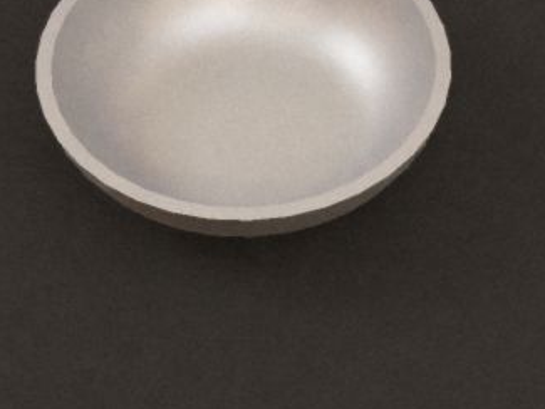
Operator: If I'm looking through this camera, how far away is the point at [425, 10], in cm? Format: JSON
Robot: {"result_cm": 33.1}
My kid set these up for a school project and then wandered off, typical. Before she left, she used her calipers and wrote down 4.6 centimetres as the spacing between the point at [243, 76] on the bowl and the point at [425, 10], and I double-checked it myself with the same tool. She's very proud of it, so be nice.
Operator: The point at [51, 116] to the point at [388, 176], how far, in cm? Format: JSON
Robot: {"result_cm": 7.2}
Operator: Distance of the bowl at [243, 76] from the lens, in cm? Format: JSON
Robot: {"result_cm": 37.4}
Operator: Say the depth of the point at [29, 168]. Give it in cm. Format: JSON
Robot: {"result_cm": 36.3}
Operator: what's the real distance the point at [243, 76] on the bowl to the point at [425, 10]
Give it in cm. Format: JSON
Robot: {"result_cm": 4.6}
